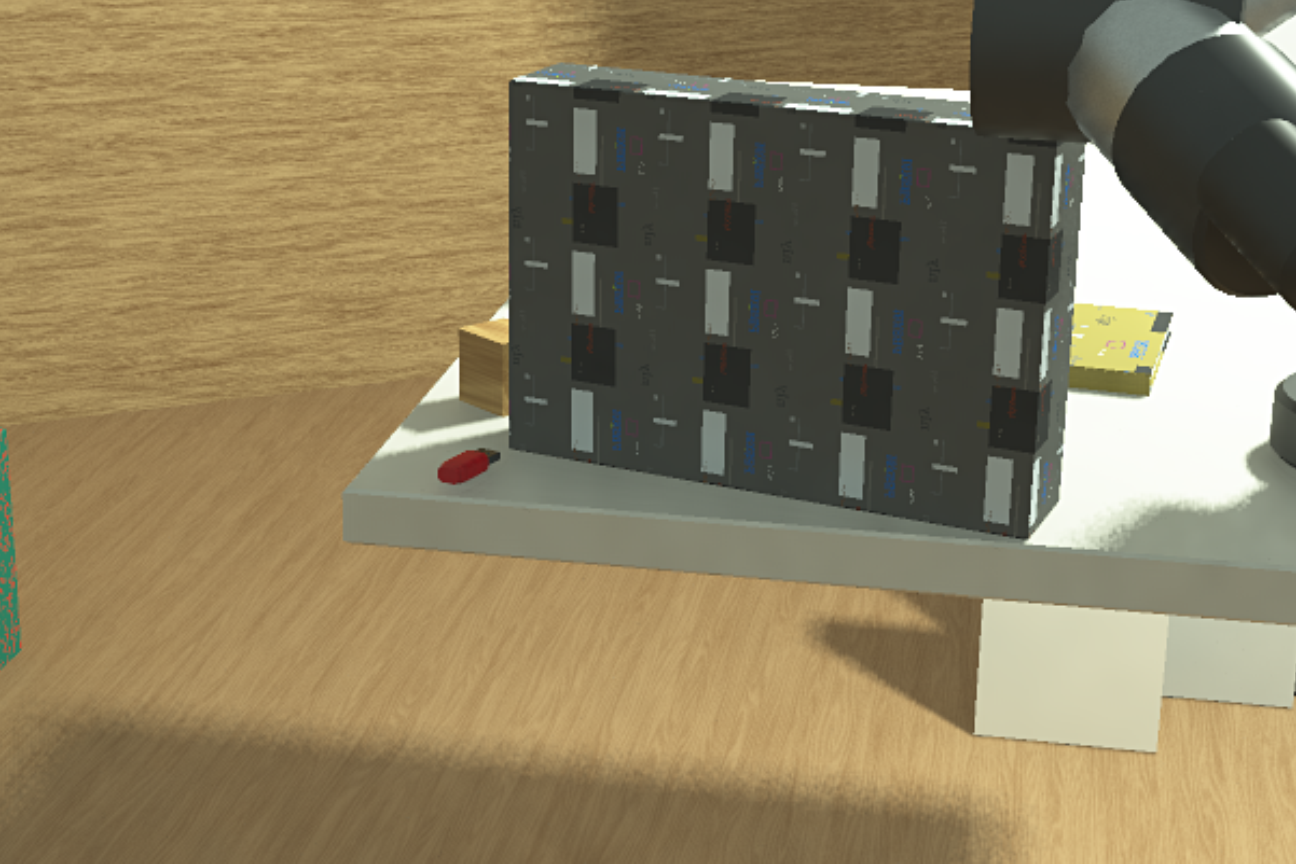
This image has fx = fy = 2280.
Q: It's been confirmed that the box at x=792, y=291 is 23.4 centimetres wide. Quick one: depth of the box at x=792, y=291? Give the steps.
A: Physical size ≈ 23.4 cm, as given
Edge pixels: (511, 274), (1071, 327)
Size in the image = sqrt((1071 - 511)^2 + (327 - 274)^2) = 563 px
Depth = focal length * physical size / size in the image = 2280 * 23.4 / 563 = 94.8 cm
